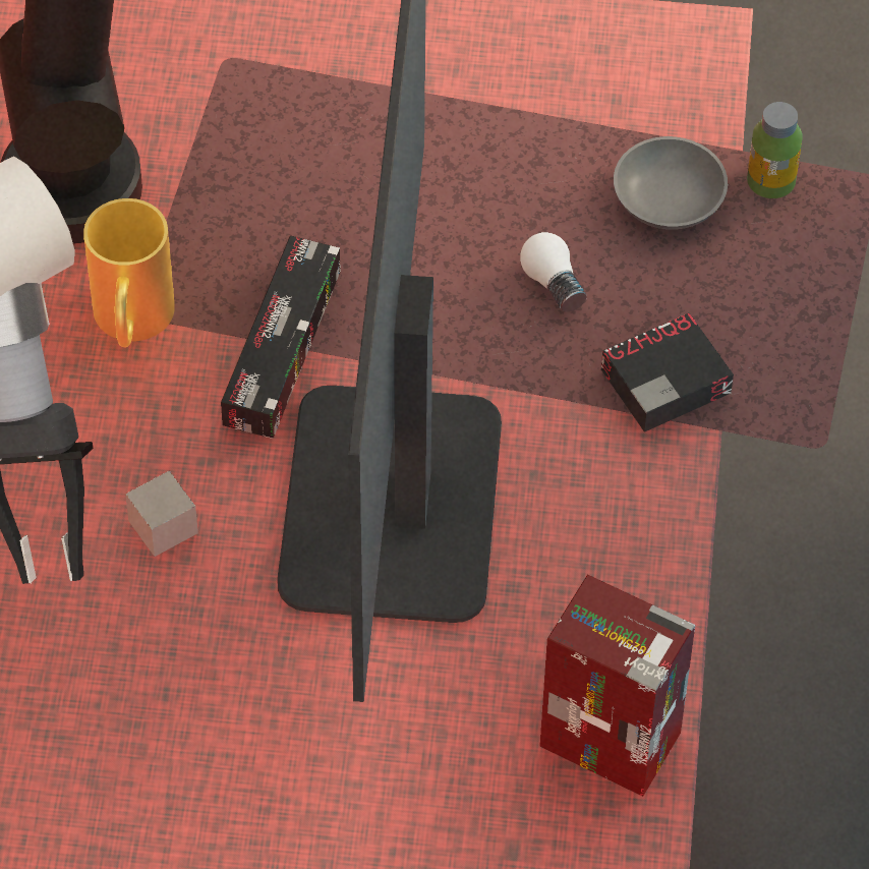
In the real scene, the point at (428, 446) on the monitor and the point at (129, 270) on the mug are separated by 0.3m, point to point.
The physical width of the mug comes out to 0.07m.
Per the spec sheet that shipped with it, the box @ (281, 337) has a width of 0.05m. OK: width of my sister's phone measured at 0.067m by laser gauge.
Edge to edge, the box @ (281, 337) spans 0.05m.
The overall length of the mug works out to 0.12m.
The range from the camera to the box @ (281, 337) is 2.84m.
